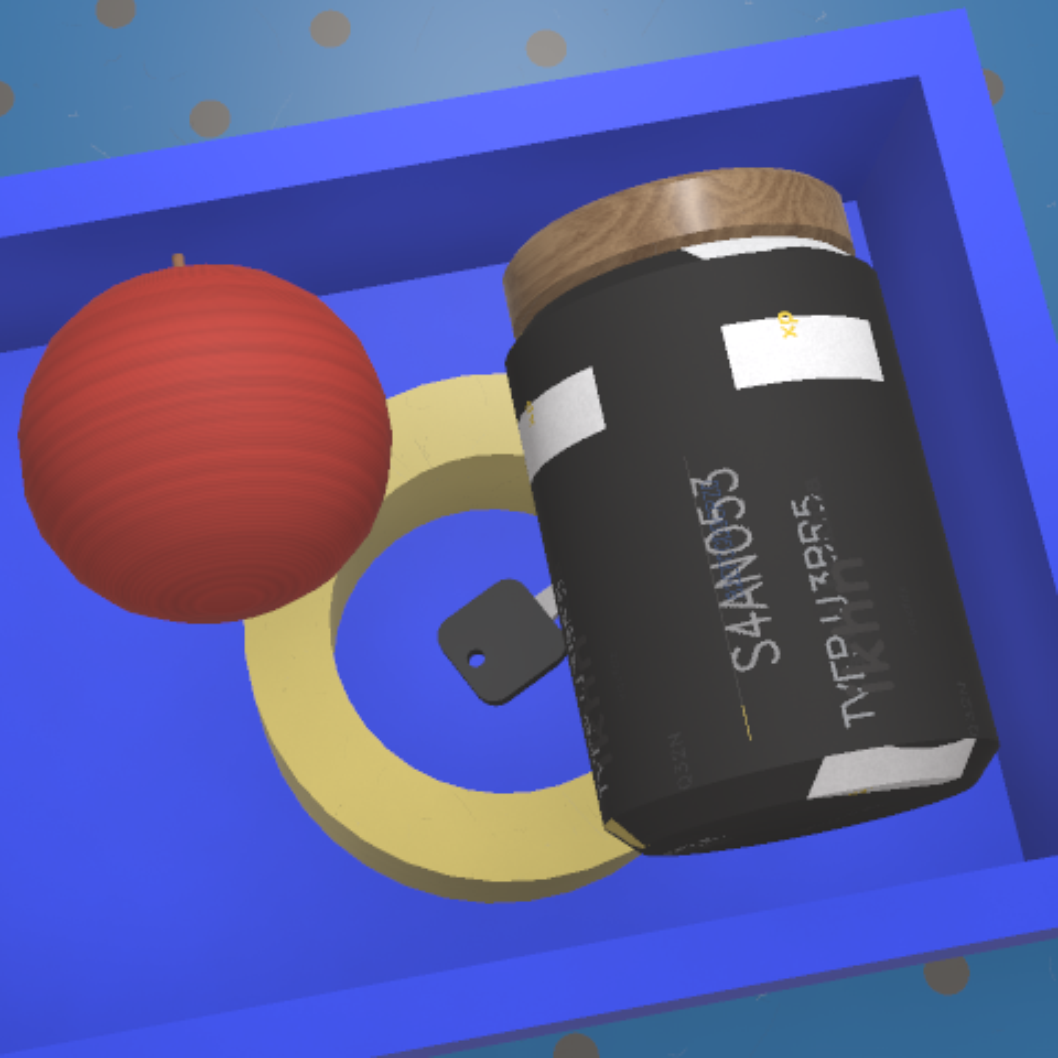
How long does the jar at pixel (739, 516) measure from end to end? 13.5 cm
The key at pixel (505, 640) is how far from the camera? 51.4 cm
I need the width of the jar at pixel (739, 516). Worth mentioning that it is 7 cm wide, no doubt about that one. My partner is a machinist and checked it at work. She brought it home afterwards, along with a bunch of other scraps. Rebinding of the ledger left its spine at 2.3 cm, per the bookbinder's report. 7 cm
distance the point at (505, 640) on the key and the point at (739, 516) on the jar 8.2 cm
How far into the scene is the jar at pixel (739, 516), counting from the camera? 40.6 cm
